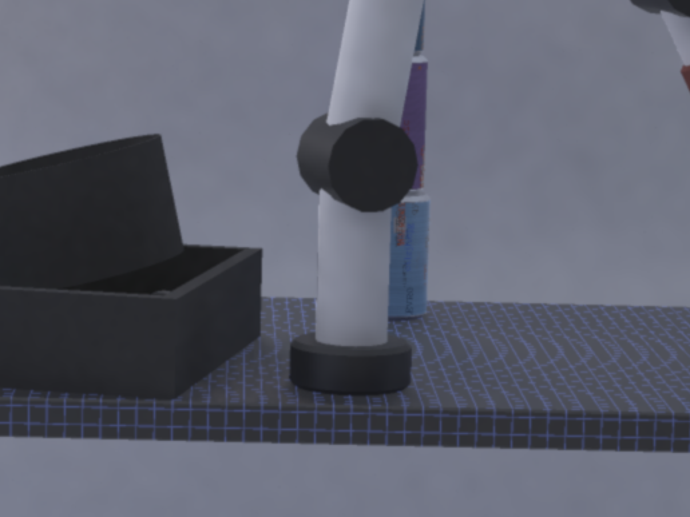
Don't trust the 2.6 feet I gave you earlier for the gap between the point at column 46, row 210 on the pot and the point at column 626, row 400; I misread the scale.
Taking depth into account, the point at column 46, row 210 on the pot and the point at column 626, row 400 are 1.5 feet apart.
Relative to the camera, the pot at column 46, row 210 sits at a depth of 6.9 feet.
